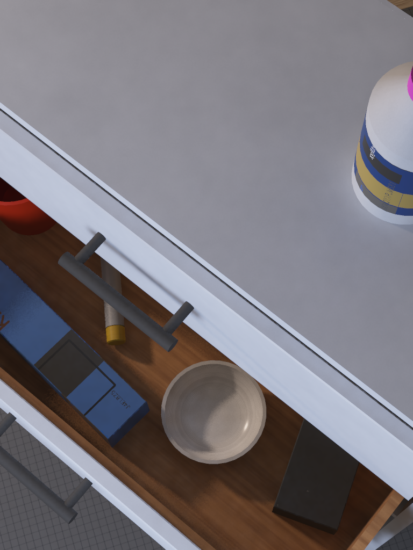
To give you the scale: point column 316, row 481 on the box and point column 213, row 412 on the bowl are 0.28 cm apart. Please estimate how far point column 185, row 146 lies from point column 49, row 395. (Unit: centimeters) 31.8 cm
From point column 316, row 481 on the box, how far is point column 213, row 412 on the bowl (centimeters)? Roughly 10.9 cm. The 0.28 cm figure must have the wrong number or unit.
